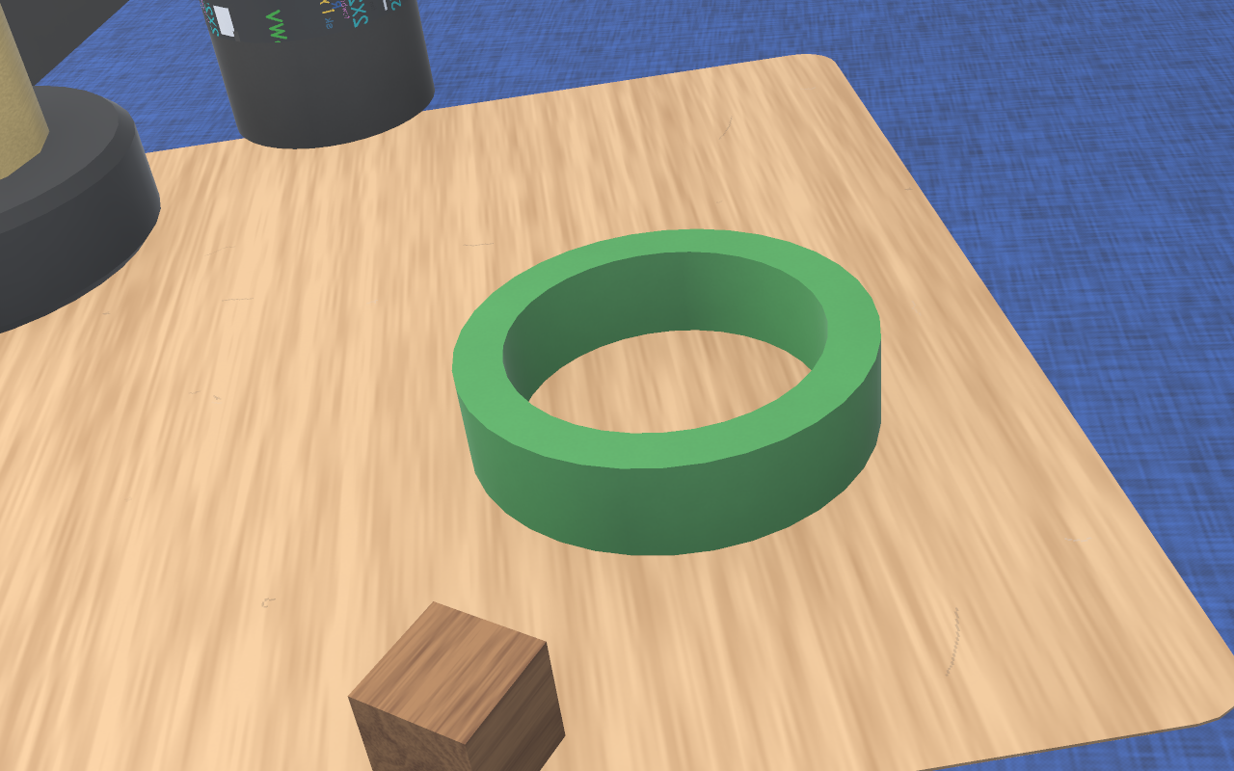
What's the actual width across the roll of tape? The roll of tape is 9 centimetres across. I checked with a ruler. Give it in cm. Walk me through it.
Real size ≈ 9.0 cm (your figure)
So the width is 9.0 cm.
